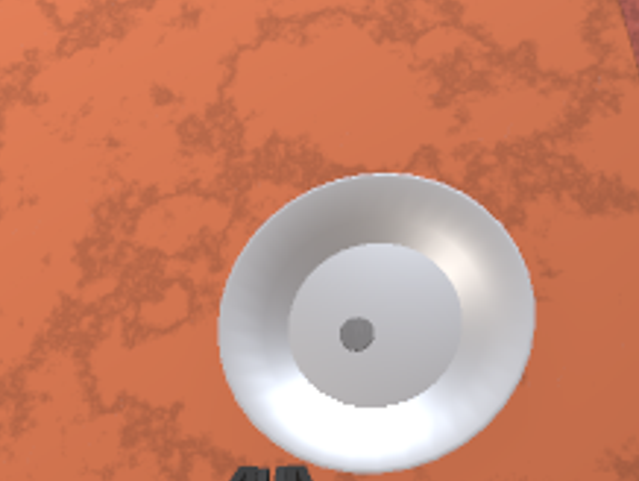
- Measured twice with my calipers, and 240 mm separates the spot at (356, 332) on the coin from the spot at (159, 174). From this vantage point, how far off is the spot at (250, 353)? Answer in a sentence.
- The spot at (250, 353) has a depth from the camera of 527 mm.
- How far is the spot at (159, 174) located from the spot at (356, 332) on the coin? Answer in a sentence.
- A string stretched from the spot at (356, 332) on the coin to the spot at (159, 174) would measure 240 mm.
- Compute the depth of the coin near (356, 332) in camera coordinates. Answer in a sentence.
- The coin near (356, 332) has a depth from the camera of 527 mm.
